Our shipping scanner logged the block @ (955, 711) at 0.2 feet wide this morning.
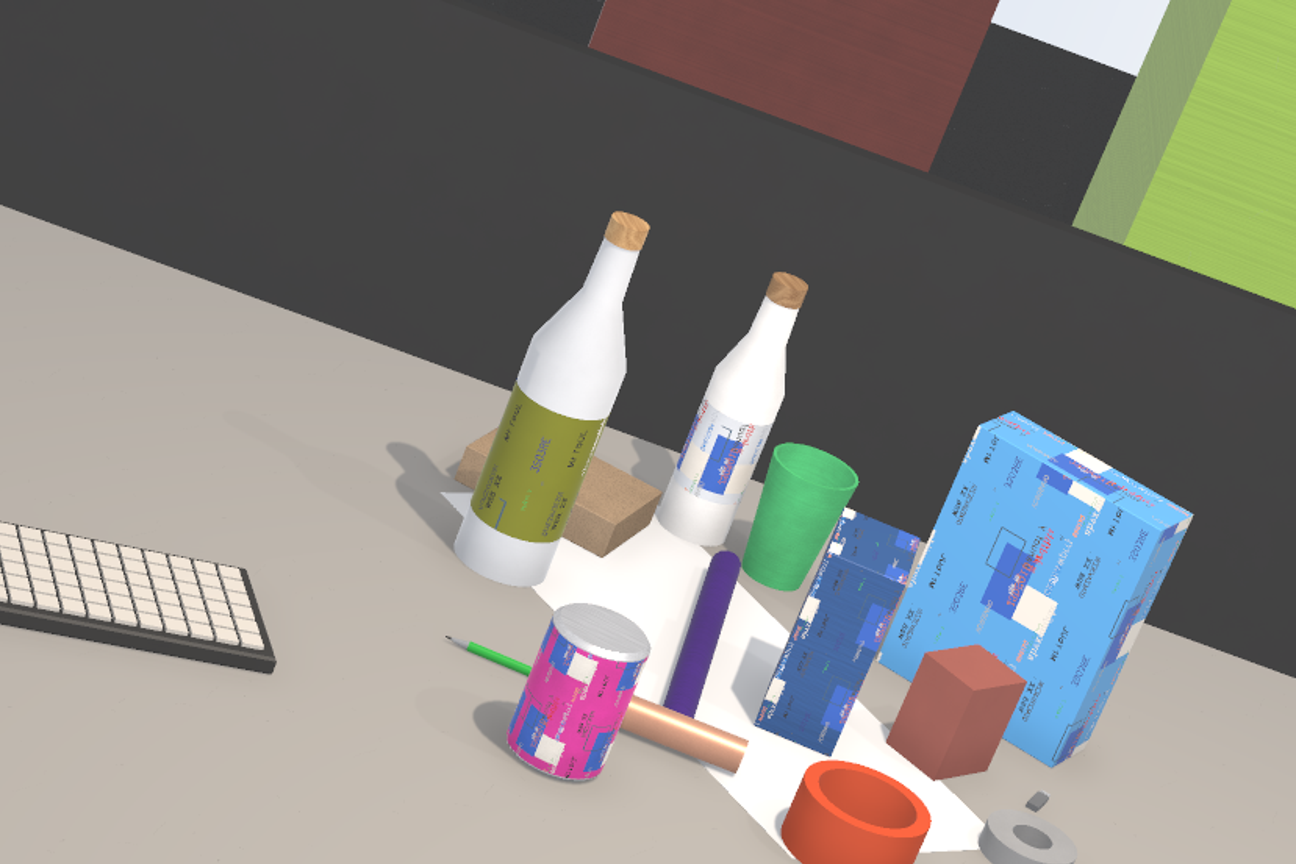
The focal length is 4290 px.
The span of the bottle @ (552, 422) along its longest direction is 0.8 feet.
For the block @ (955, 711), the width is 0.2 feet.
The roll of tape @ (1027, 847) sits 7.8 feet from the camera.
